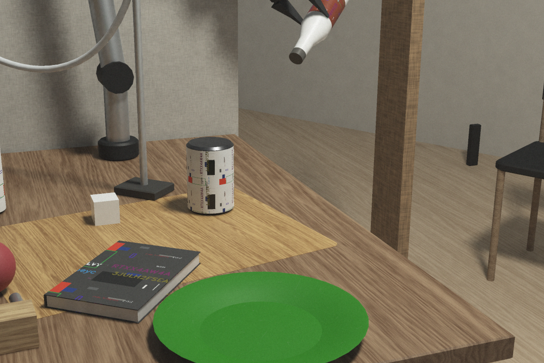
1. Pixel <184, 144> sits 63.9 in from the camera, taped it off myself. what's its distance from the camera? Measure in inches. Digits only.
63.9
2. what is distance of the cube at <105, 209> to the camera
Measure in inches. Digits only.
45.6
